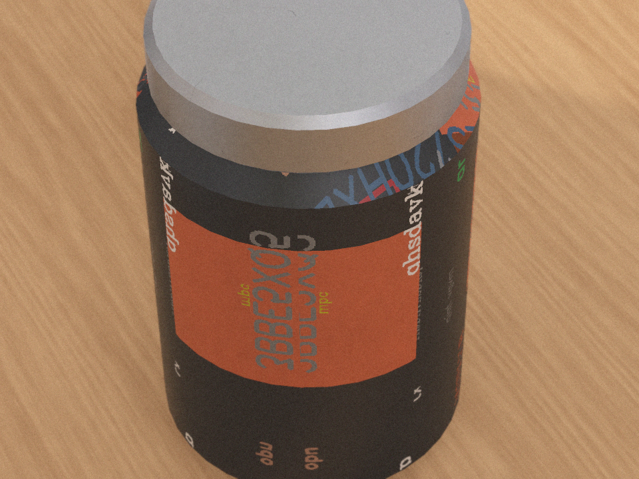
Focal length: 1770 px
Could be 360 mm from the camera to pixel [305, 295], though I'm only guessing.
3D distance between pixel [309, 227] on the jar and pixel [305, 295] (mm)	20
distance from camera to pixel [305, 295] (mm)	369
